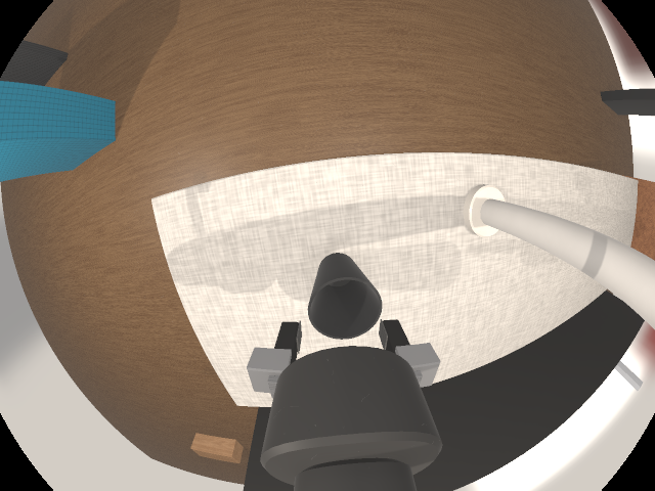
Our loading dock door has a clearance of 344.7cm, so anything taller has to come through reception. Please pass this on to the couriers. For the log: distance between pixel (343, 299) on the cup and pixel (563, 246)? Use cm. Approximately 29.3cm
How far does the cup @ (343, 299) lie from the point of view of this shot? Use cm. Approximately 32.2cm
